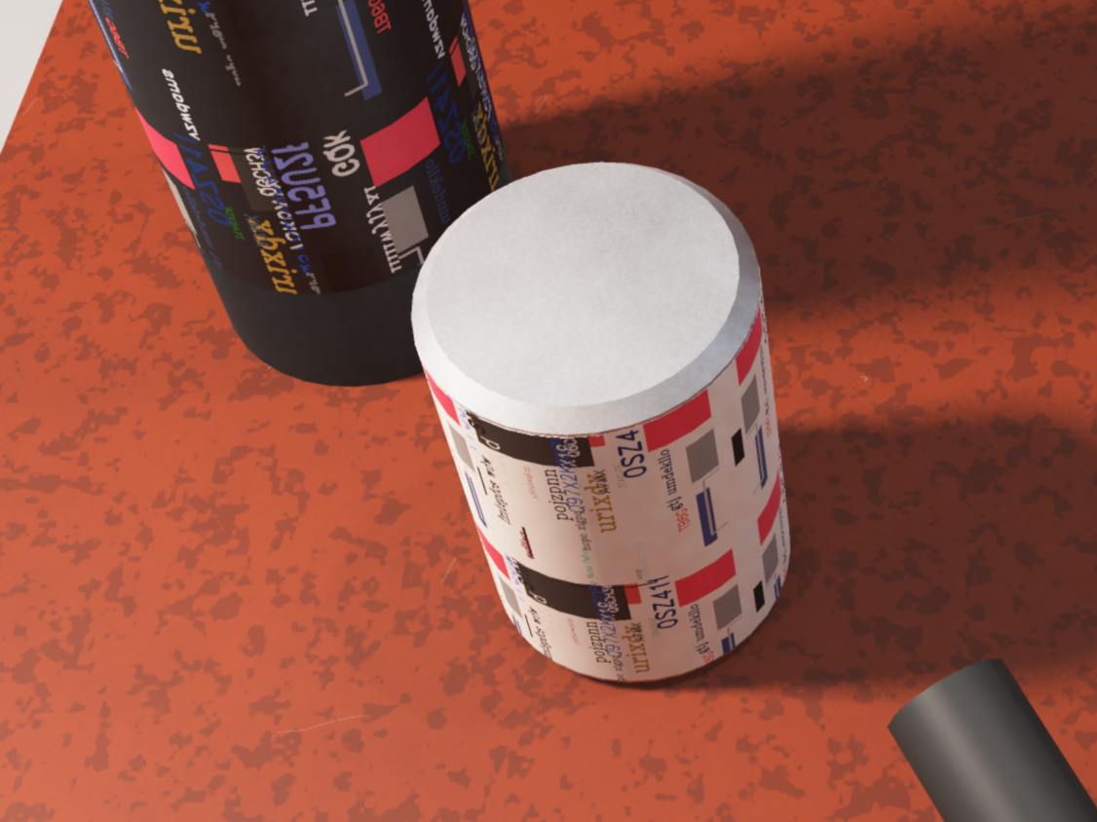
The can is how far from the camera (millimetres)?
About 408 millimetres
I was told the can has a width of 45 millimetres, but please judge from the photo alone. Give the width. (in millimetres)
About 71 millimetres
